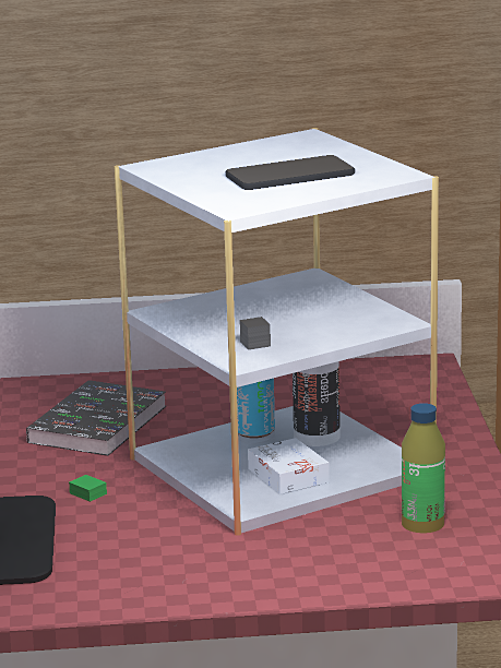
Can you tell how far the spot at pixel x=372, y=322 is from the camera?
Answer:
2.62 m
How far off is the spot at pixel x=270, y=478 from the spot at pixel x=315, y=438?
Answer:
0.13 m
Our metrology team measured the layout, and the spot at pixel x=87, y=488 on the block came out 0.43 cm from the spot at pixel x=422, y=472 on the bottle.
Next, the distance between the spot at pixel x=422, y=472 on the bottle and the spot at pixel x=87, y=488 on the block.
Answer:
I think there's been a mix-up: it looks like 0.43 m, not 0.43 cm.
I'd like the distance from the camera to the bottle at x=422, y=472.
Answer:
2.5 m
